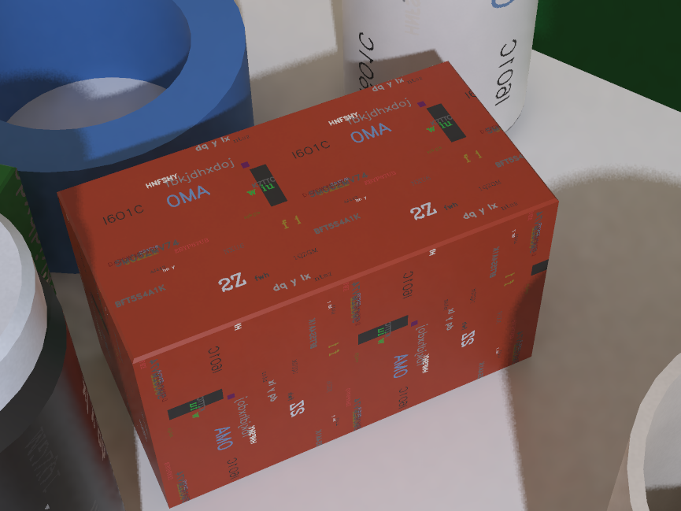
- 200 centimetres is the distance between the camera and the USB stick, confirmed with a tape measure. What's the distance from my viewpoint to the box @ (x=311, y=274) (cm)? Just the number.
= 31
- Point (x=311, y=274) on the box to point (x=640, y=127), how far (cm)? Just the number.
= 18
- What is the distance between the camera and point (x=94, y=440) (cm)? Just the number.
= 27
